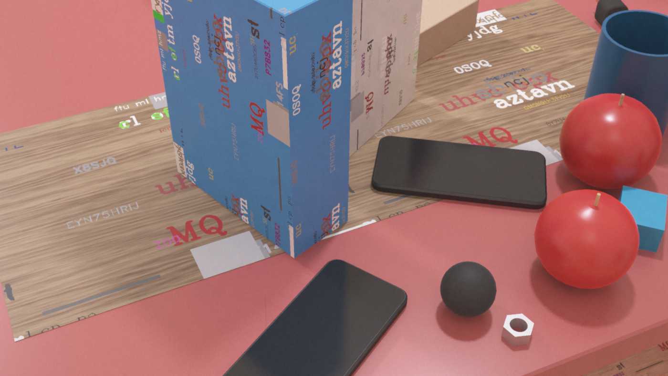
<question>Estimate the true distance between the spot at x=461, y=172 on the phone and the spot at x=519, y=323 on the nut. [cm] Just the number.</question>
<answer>16.2</answer>
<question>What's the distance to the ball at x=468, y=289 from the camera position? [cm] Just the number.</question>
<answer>57.5</answer>
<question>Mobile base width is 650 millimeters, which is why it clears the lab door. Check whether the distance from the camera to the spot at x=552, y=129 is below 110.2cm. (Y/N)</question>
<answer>Y</answer>
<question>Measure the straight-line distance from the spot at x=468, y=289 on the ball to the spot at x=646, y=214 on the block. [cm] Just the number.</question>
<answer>17.4</answer>
